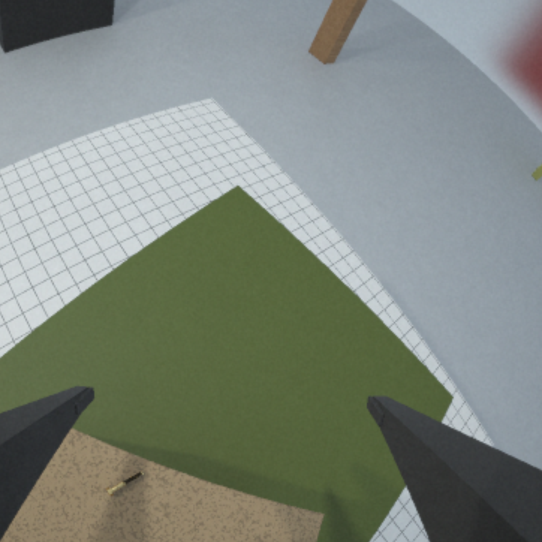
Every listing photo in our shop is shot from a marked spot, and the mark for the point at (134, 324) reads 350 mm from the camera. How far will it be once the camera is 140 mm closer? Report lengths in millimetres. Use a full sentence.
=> That comes to 210 mm.
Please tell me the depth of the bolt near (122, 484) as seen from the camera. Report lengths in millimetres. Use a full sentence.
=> The camera is separated from the bolt near (122, 484) by 188 mm.
